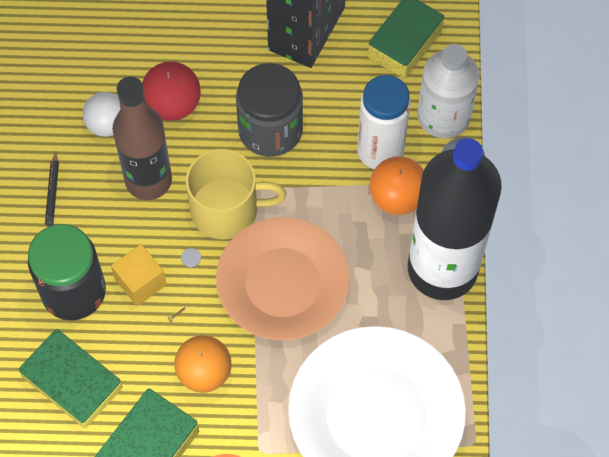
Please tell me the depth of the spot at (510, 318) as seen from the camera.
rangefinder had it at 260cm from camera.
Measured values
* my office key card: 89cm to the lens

260cm.

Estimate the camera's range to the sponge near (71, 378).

Roughly 182cm.

